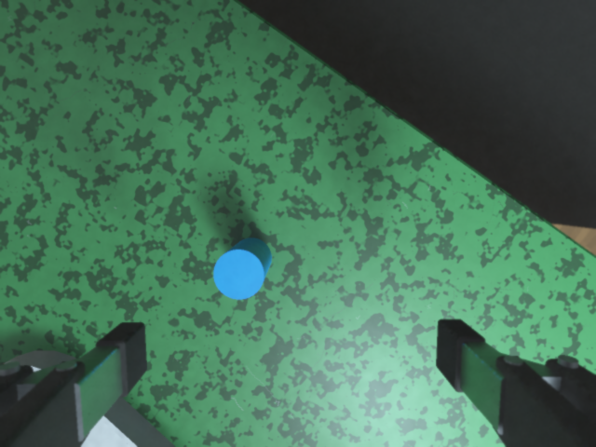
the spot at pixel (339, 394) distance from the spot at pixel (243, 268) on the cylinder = 107mm
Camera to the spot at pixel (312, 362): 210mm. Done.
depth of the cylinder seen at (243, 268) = 161mm
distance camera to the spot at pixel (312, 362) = 210mm
